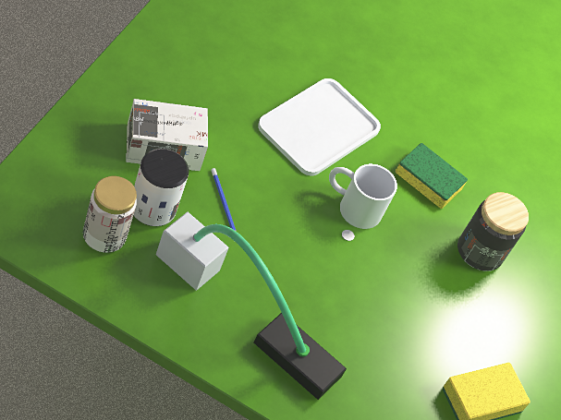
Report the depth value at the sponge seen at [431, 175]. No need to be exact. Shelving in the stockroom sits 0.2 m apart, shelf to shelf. 2.3 m.
